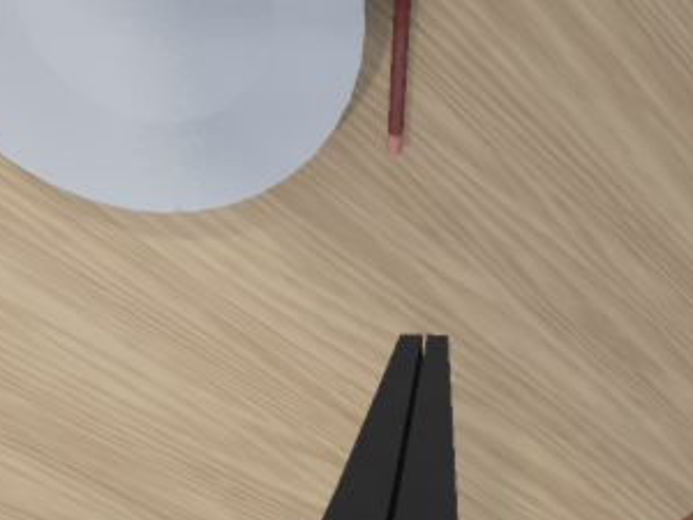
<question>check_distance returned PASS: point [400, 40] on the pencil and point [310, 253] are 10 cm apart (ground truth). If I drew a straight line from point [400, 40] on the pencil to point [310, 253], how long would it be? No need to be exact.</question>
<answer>I'll go with the given 10 cm.</answer>
